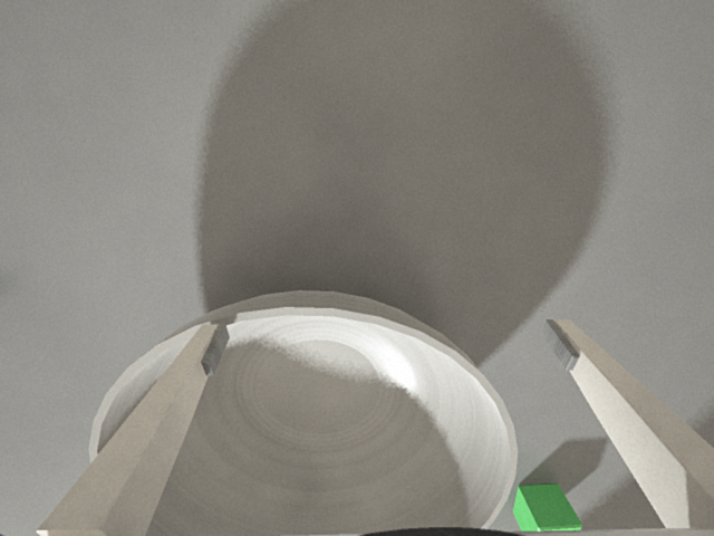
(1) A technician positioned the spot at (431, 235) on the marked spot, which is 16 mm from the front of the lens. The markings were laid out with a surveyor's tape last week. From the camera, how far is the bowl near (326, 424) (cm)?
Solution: 20.1 cm.
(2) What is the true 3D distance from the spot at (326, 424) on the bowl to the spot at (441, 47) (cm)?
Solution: 20.2 cm.
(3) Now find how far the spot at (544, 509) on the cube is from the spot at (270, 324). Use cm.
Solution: 22.1 cm.
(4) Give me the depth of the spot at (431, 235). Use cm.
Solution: Roughly 16.1 cm. The 16 mm figure must have the wrong number or unit.
